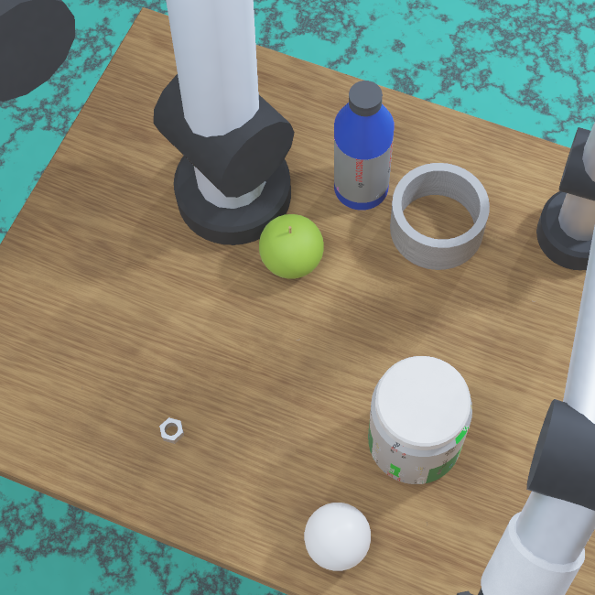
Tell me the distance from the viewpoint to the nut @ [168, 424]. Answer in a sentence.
Measured from the camera, the nut @ [168, 424] is 103.1 centimetres away.

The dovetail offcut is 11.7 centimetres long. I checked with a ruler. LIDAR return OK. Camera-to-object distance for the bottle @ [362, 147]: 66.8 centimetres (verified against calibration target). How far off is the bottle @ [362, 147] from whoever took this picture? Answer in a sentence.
The range from the camera to the bottle @ [362, 147] is 66.8 centimetres.

